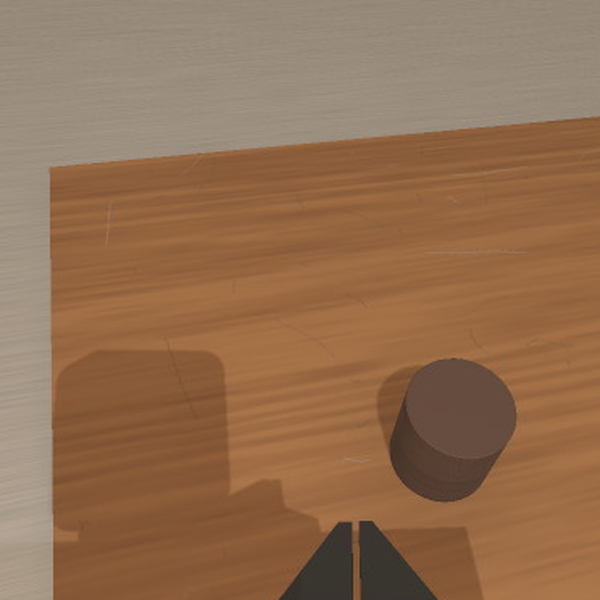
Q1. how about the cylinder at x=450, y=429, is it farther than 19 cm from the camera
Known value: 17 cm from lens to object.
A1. No.

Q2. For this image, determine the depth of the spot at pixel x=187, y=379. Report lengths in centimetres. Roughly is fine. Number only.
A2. 21

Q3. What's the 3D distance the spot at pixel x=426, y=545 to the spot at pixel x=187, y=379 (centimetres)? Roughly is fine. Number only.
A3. 8

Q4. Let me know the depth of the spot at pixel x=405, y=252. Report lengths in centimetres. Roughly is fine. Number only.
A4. 24

